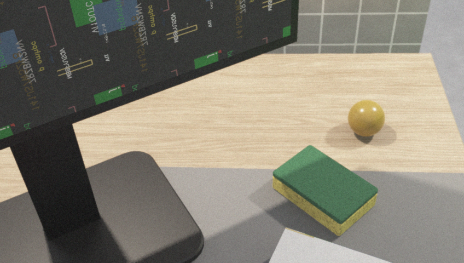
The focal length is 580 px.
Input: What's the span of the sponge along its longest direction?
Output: 9.7 cm
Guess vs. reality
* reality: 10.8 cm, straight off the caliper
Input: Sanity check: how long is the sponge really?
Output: 10.8 cm
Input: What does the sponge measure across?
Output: 7.2 cm
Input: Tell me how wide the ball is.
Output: 4.6 cm
